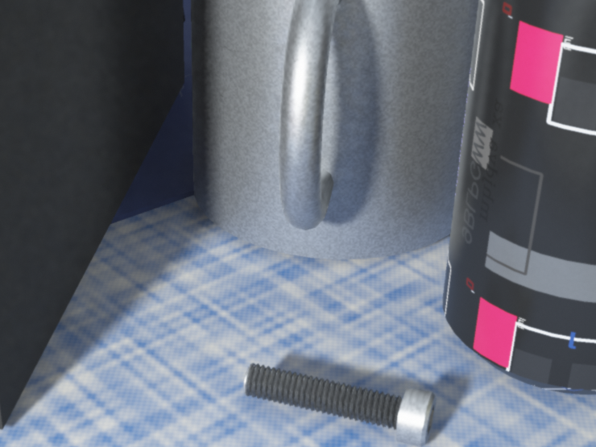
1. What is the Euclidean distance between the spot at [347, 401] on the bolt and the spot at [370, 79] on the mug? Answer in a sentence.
In the real scene, the spot at [347, 401] on the bolt and the spot at [370, 79] on the mug are separated by 8.6 cm, point to point.
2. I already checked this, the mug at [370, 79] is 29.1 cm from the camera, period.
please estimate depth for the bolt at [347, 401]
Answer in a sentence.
The z-distance from the camera to the bolt at [347, 401] is 25.2 cm.
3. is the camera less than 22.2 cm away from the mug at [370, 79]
No.
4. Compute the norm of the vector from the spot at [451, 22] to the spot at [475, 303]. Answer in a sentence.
Measured in 3D, the distance from the spot at [451, 22] to the spot at [475, 303] is 7.4 cm.
